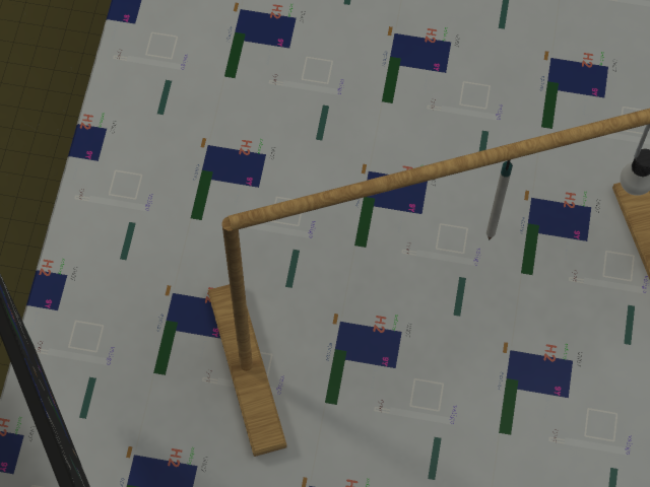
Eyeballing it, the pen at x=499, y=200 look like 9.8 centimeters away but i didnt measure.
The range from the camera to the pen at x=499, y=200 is 120.2 centimeters.
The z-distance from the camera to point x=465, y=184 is 146.2 centimeters.
